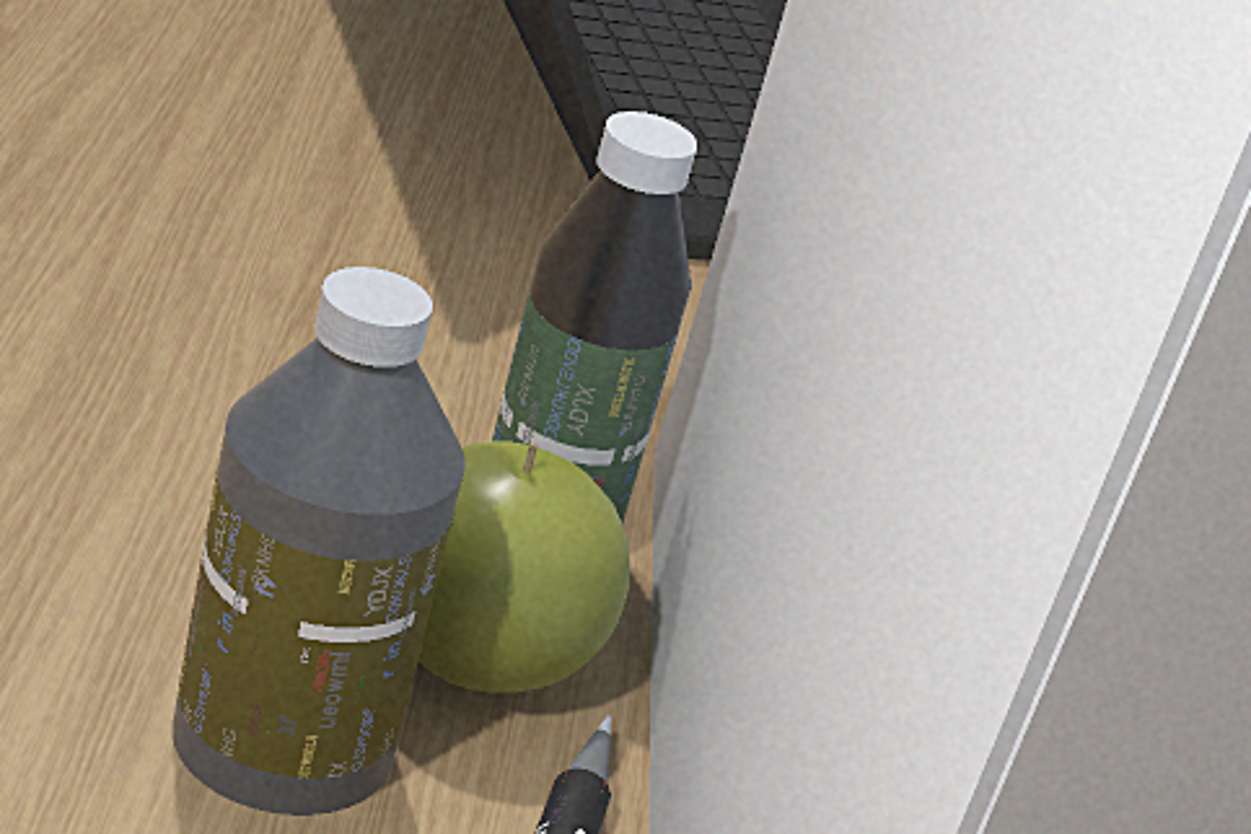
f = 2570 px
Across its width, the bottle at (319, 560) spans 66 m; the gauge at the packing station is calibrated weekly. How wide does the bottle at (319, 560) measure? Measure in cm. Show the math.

66 m can't be right, so I'll go by the picture.
Depth ≈ 72.6 cm
Opposite edges: (210, 513), (439, 567)
Size in the image = √((439 − 210)² + (567 − 513)²) = 235 px
Physical size = depth × size in the image / focal length = 72.6 × 235 / 2570 = 6.6 cm
